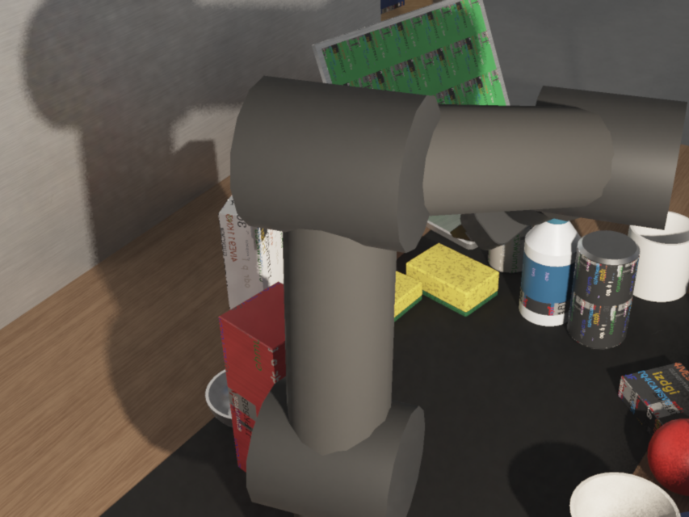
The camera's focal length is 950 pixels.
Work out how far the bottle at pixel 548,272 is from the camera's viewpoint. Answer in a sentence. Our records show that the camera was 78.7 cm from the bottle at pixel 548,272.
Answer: The bottle at pixel 548,272 is at a depth of 78.7 cm.
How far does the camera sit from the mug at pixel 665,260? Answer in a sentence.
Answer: In camera coordinates, the mug at pixel 665,260 has a depth of 81.7 cm.
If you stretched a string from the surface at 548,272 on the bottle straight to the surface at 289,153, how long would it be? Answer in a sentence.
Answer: The direct distance between the surface at 548,272 on the bottle and the surface at 289,153 works out to 41.9 cm.
